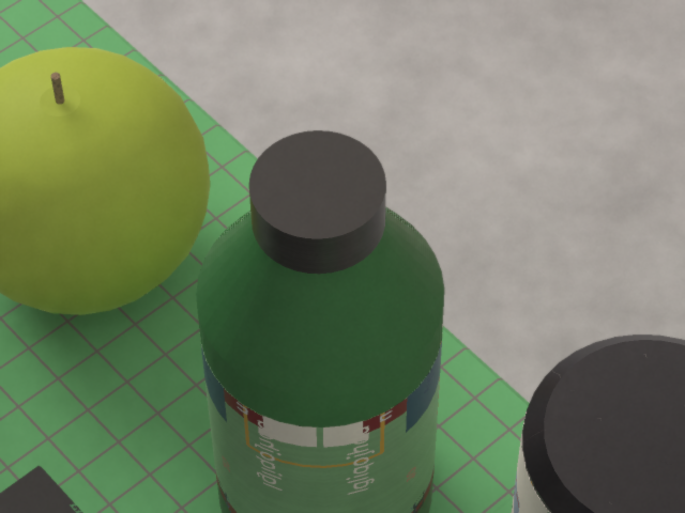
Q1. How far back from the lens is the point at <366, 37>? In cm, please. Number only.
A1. 147.5

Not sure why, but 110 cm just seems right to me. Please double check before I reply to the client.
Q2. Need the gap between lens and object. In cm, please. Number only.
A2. 147.5

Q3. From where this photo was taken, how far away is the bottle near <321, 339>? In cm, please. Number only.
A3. 44.8

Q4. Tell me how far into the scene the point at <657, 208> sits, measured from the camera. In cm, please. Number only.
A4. 138.2

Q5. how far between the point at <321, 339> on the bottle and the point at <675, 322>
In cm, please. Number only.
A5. 90.8

